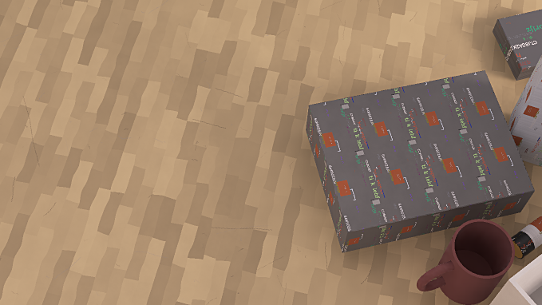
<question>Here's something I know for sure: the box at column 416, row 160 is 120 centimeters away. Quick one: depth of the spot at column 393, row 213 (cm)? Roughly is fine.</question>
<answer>The depth is 116 centimeters.</answer>
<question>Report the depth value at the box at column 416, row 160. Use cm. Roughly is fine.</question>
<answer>According to the information above, 120 centimeters.</answer>
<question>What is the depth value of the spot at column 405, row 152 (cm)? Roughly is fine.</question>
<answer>The camera is 120 centimeters from the spot at column 405, row 152.</answer>
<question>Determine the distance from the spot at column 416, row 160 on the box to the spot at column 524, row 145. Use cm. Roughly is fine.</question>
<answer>I get 17 centimeters.</answer>
